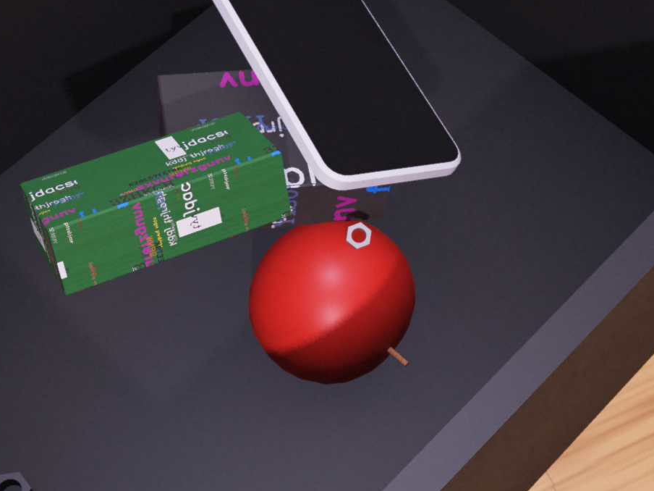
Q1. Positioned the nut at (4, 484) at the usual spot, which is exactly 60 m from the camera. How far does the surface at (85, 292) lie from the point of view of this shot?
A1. 64 cm

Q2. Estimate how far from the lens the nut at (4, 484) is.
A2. It looks closer to 60 cm, so I'd double-check that 60 m.

